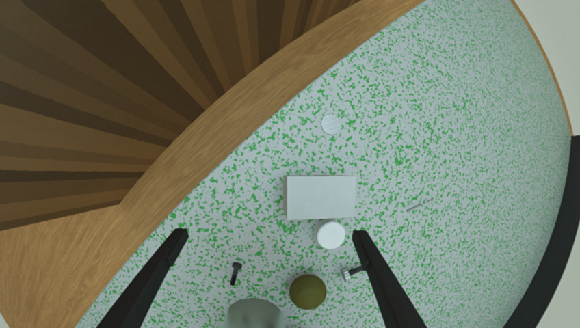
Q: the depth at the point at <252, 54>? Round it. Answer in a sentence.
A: Its depth is about 0.78 meters.
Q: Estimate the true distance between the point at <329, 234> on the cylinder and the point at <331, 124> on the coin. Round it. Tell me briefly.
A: Straight line: 0.12 meters.
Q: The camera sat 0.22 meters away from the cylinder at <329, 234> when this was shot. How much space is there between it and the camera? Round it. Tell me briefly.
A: Using the given value, 0.22 meters.
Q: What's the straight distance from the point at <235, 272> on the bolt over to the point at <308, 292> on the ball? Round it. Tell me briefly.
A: 0.08 meters
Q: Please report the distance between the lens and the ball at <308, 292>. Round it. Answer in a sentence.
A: That's 0.2 meters.
